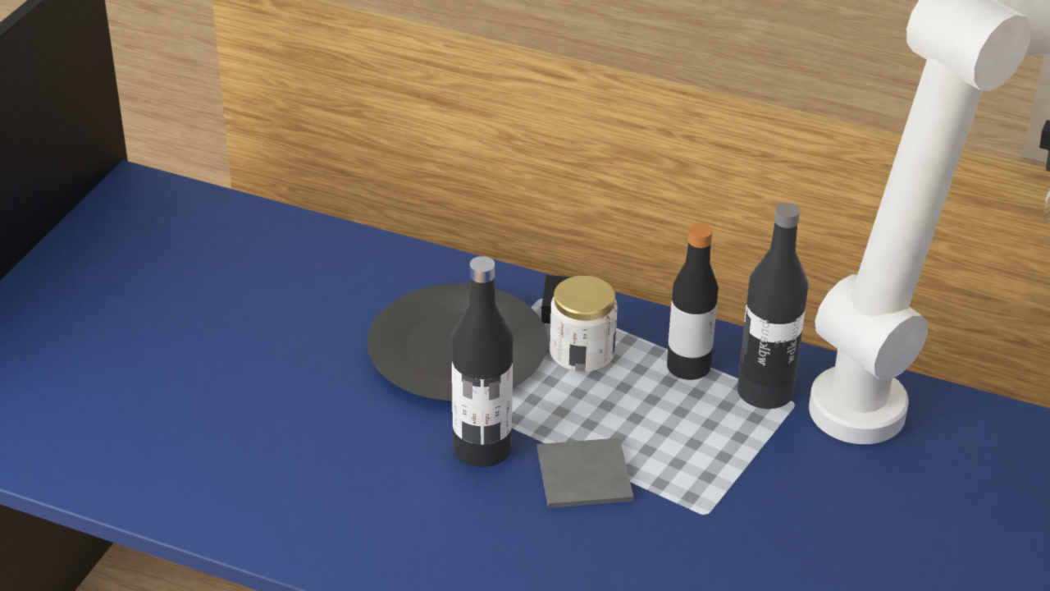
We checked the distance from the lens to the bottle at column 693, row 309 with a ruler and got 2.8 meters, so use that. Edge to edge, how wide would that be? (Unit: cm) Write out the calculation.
Distance from the camera ≈ 280.0 cm, as given
Edges: (671, 299), (716, 303)
Size in the image = √((716 − 671)² + (303 − 299)²) = 45 px
Focal length ≈ 1910 px
Actual size = distance from the camera × size in the image ÷ focal length = 280.0 × 45 ÷ 1910 = 6.6 cm
